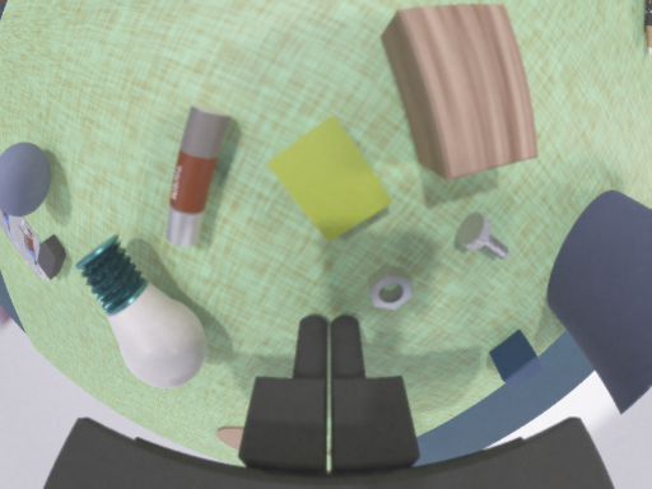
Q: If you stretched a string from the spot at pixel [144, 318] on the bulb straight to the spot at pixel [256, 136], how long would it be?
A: As the crow flies, the spot at pixel [144, 318] on the bulb to the spot at pixel [256, 136] is 8.3 cm.
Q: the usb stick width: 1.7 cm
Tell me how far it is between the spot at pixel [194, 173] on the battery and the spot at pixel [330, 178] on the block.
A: The straight-line distance between the spot at pixel [194, 173] on the battery and the spot at pixel [330, 178] on the block is 4.4 cm.
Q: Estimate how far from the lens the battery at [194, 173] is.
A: The camera depth at the battery at [194, 173] is 7.4 cm.
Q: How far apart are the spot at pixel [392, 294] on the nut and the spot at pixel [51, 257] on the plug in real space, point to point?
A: The vector from the spot at pixel [392, 294] on the nut to the spot at pixel [51, 257] on the plug has a length of 19.9 cm.
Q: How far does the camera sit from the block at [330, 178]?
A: The camera is separated from the block at [330, 178] by 7.5 cm.
